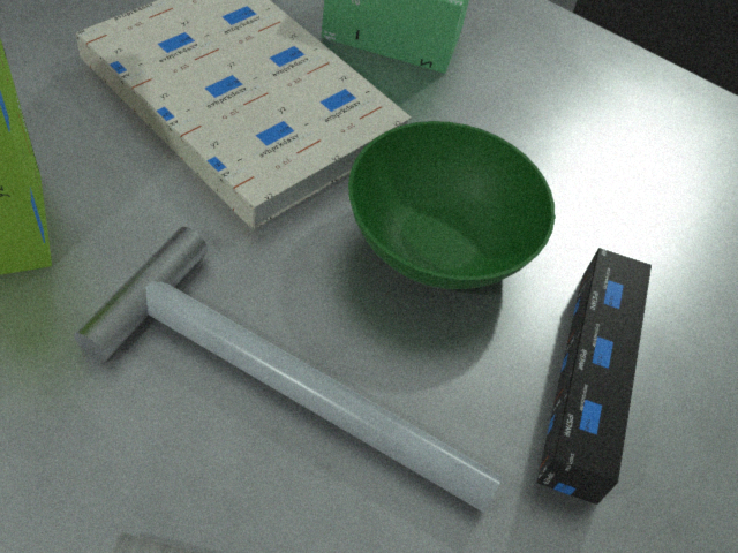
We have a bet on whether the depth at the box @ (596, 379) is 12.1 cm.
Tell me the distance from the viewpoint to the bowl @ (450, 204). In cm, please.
66.8
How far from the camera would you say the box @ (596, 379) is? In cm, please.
54.6
